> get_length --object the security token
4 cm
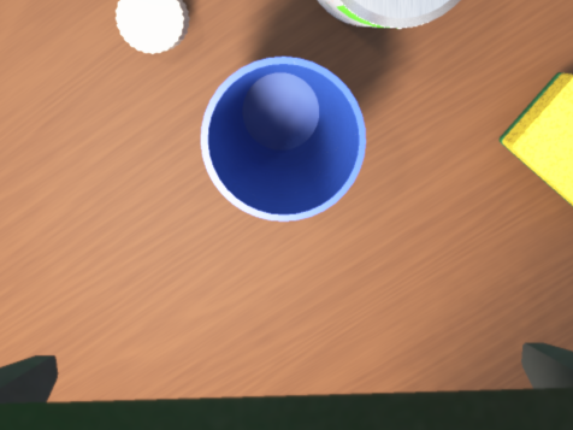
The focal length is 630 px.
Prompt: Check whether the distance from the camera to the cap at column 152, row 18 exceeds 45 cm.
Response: no

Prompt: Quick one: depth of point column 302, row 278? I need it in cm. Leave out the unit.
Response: 43

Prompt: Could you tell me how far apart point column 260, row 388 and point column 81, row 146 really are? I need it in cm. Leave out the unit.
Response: 21

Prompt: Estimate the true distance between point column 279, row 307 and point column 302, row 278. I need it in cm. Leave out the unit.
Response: 3

